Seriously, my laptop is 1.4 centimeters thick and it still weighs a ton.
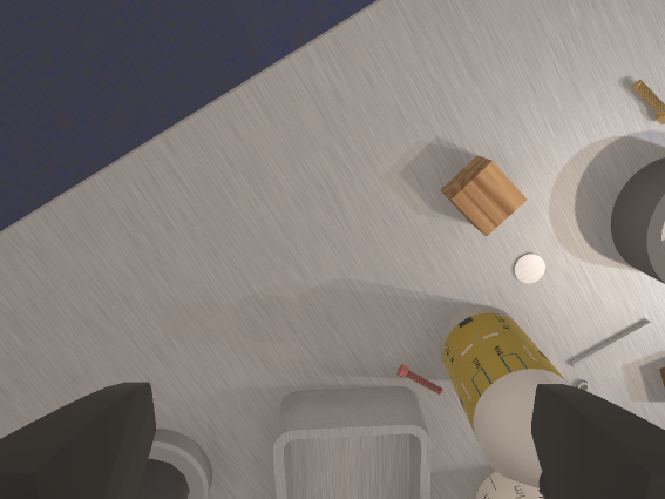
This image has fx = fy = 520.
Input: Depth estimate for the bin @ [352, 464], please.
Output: I'd estimate 45.8 centimeters.
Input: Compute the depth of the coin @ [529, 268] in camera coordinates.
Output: The camera is 41.2 centimeters from the coin @ [529, 268].
